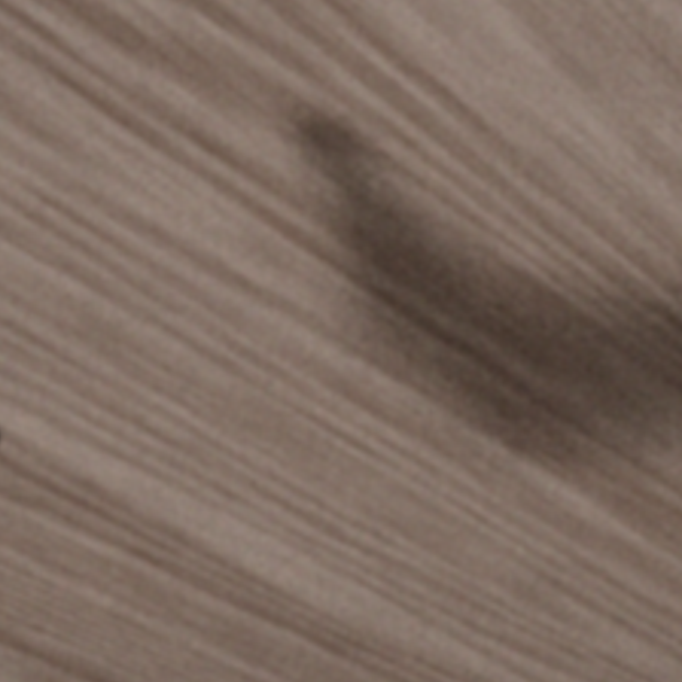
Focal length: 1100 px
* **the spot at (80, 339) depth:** 24 cm
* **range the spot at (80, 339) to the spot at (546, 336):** 10 cm
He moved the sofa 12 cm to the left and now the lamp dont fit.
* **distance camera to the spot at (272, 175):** 21 cm
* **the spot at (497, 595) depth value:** 30 cm
